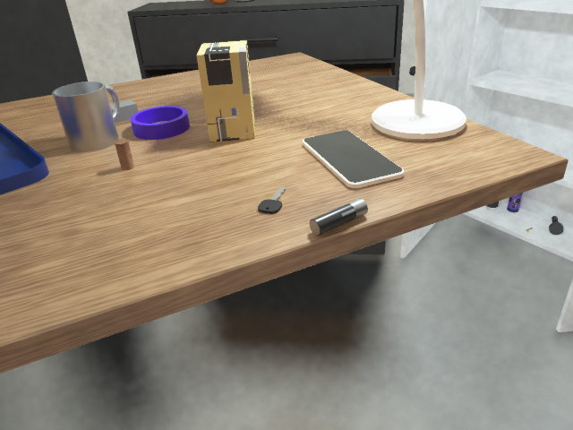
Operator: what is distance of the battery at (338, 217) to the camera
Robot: 483 millimeters.
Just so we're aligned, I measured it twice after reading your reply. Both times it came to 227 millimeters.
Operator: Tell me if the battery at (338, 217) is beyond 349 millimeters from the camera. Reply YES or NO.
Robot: NO.
